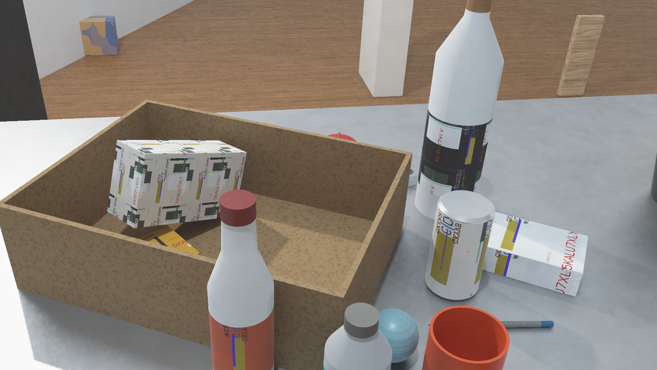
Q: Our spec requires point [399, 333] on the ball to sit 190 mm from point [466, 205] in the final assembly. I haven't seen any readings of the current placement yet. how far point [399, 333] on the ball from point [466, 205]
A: 173 mm
